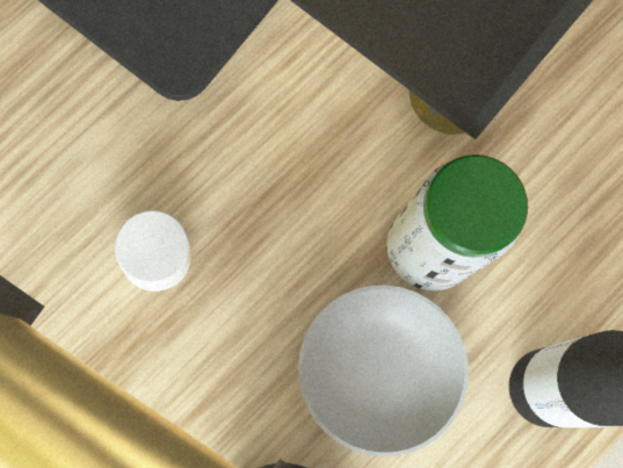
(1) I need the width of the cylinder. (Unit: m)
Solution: 0.053 meters
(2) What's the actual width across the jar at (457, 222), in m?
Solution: 0.066 meters
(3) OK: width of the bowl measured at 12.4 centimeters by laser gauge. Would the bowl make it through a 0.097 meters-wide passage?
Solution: Nope
